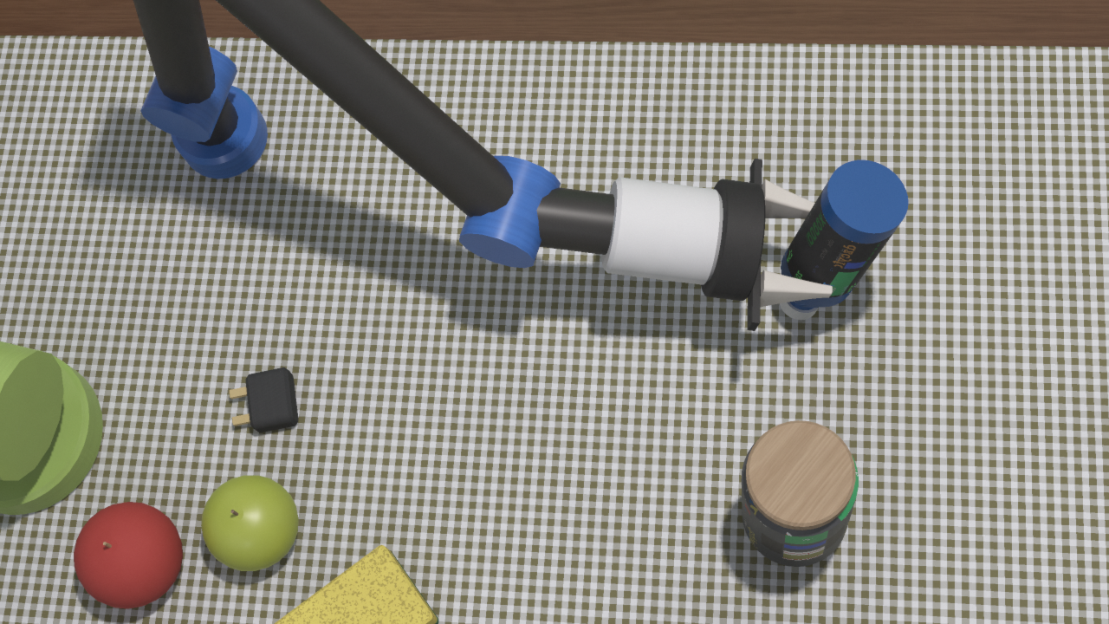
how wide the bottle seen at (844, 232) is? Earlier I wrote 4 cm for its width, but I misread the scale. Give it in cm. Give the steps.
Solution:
Distance from the camera: about 106.9 cm
Edges: (804, 220), (871, 263)
Apparent span = sqrt((871 - 804)^2 + (263 - 220)^2) = 80 px
Focal length: about 1580 px
True span = distance from the camera * apparent span / focal length = 106.9 * 80 / 1580 = 5.4 cm
